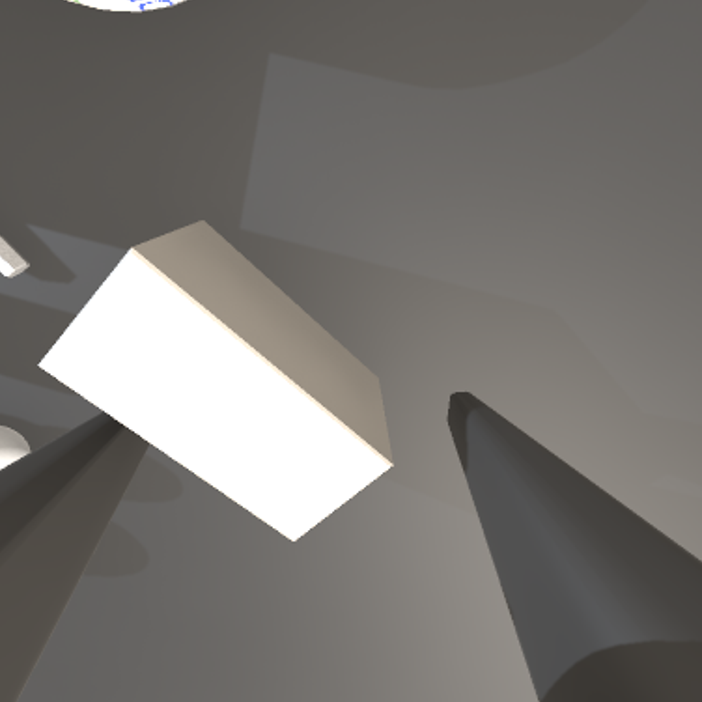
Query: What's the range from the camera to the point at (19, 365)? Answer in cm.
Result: about 12.5 centimeters
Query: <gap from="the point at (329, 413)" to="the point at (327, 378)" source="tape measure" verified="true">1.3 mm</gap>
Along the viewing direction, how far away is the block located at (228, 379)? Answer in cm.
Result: about 8.1 centimeters
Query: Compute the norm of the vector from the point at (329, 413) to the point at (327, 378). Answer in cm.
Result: That 1.3 mm doesn't fit this picture. I'd estimate 1.3 centimeters.
